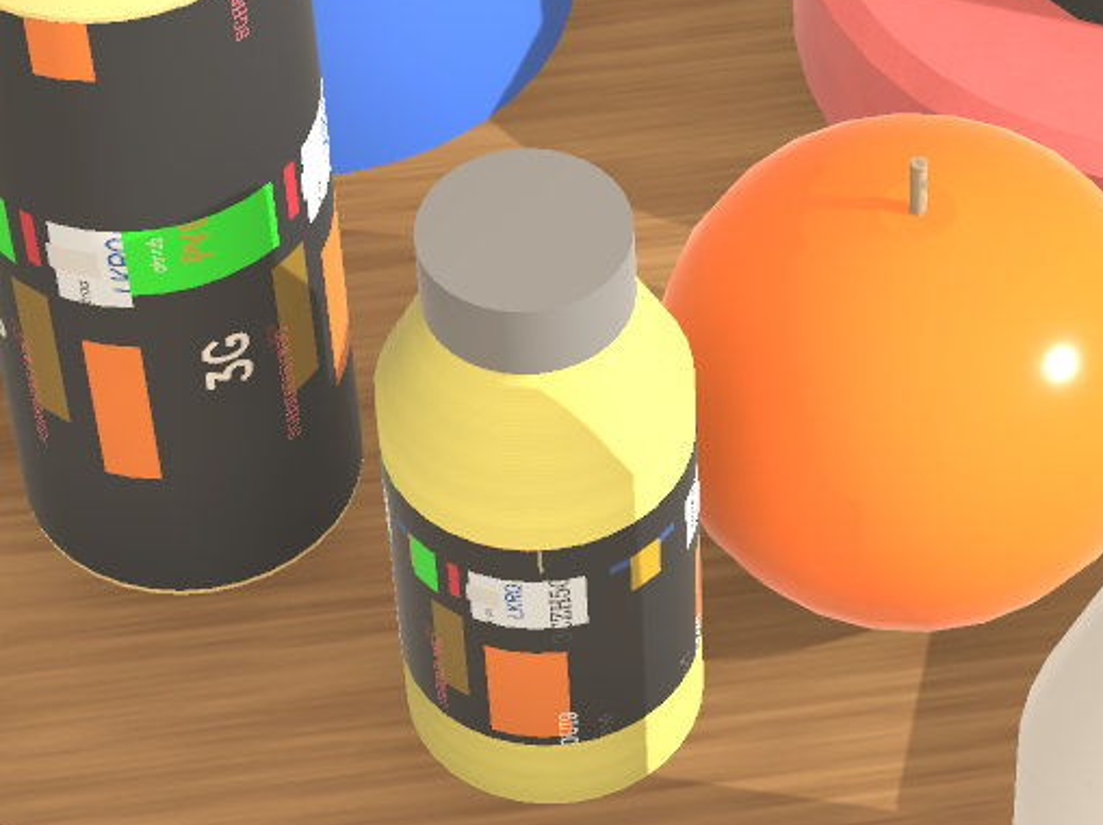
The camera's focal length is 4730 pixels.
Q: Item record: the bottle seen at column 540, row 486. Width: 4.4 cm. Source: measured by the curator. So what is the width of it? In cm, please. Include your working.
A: Physical size = 4.4 cm (your figure)
No estimate is needed, so the answer is 4.4 cm.
